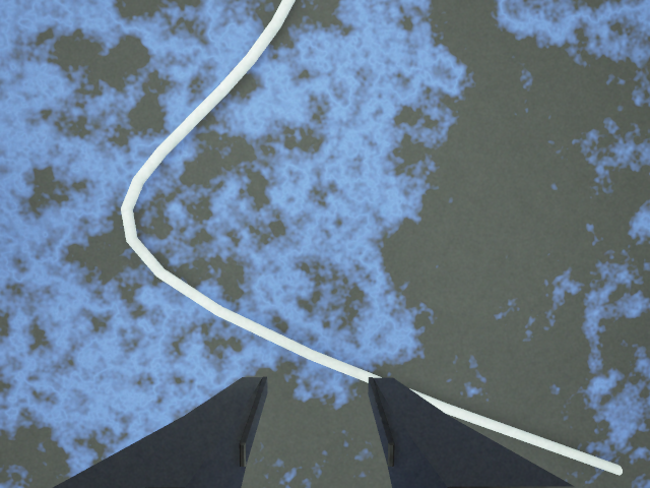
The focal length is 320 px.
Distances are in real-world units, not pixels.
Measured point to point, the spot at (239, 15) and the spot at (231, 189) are 0.076 meters apart.
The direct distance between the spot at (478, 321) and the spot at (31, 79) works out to 0.229 meters.
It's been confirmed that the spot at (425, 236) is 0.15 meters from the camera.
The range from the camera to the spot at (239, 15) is 0.14 meters.
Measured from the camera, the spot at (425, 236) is 0.15 meters away.
